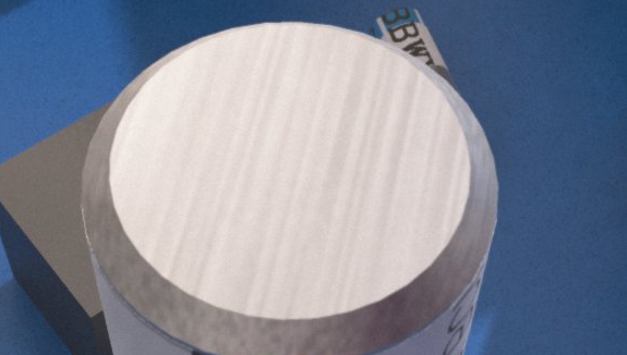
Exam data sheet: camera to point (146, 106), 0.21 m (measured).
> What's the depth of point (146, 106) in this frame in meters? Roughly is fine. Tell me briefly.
The camera is 0.21 m from point (146, 106).
